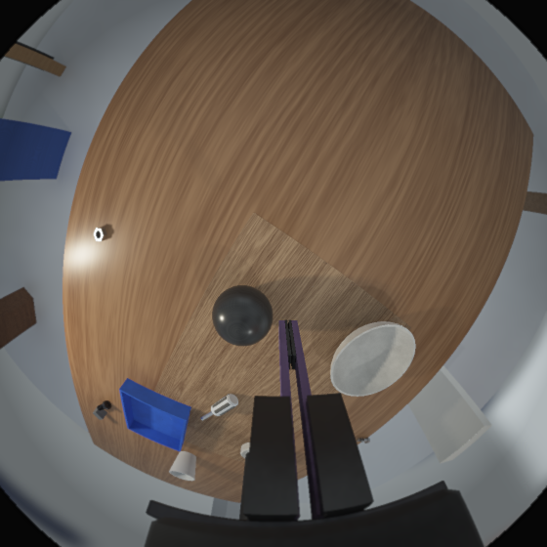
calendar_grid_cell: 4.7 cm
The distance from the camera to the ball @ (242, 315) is 21 cm.
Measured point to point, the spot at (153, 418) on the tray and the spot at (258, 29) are 76.4 cm apart.
